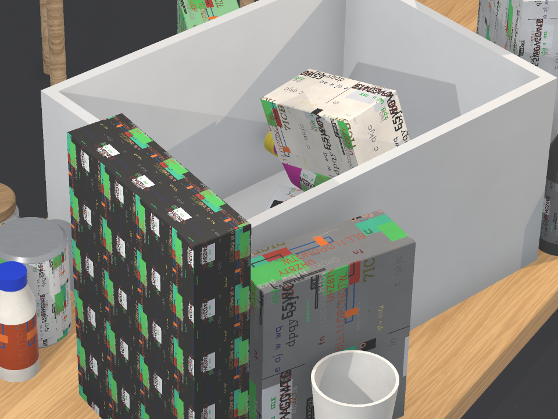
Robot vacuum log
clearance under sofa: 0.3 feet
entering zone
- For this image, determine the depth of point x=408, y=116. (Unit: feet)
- around 7.2 feet
